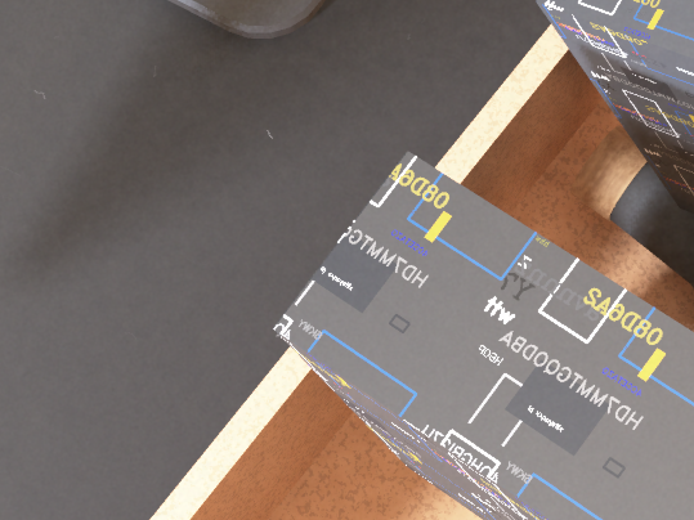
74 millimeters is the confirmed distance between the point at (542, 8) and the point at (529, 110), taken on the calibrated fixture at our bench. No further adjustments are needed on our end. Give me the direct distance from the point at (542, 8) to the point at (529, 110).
74 millimeters
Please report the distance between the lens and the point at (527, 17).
approximately 946 millimeters
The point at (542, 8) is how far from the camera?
approximately 761 millimeters
